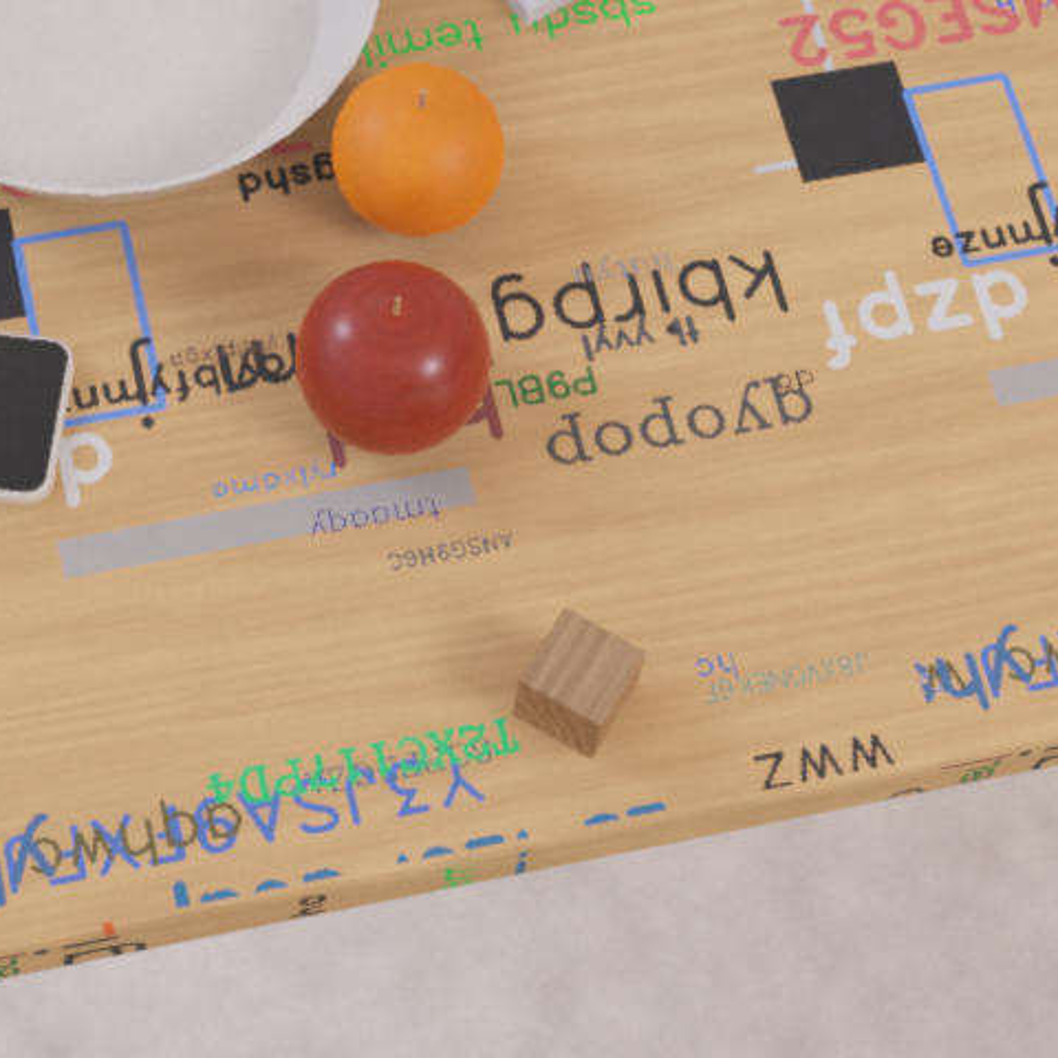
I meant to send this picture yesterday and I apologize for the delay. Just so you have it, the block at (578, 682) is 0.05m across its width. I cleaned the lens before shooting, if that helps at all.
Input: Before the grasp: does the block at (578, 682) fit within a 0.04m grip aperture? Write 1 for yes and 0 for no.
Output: 0
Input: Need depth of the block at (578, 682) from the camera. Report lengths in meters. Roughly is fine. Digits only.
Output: 1.49
